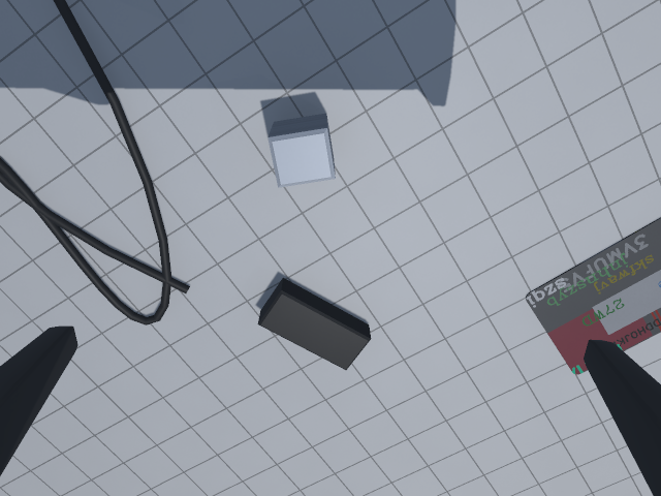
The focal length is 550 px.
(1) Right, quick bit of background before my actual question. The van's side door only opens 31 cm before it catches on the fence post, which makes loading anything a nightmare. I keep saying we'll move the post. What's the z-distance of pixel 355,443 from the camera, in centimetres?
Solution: 28 cm, roughly.
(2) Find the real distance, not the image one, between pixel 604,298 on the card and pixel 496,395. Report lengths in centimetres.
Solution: They're about 7 cm apart.
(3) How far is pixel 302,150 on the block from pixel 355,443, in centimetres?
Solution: I'd say 16 cm.
